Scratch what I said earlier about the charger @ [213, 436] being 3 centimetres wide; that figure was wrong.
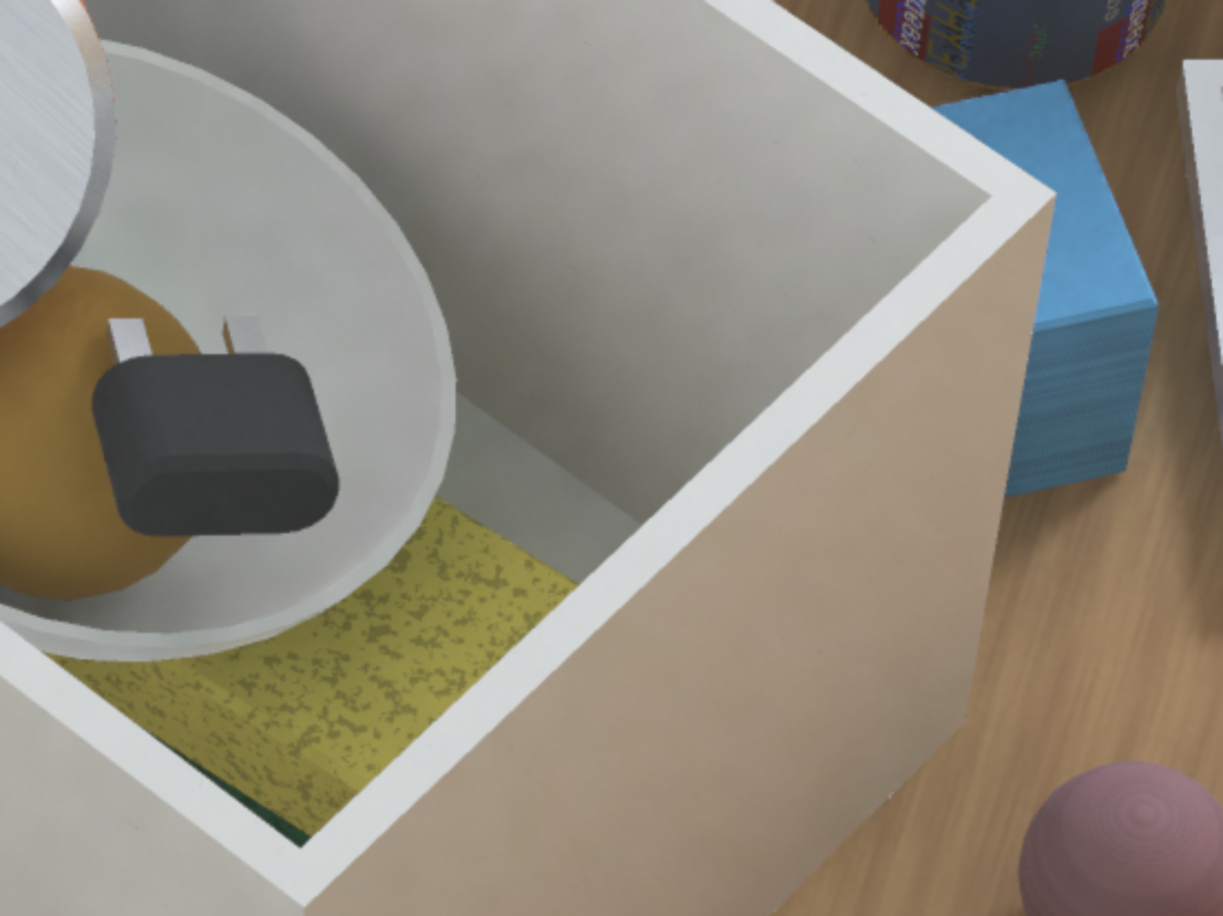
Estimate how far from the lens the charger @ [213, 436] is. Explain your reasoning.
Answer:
True size ≈ 4.0 cm
Opposite edges: (99, 429), (322, 423)
Apparent size = √((322 − 99)² + (429 − 423)²) = 223 px
Focal length ≈ 6770 px
Distance from the camera = focal length × true size ÷ apparent size = 6770 × 4.0 ÷ 223 = 121.4 cm
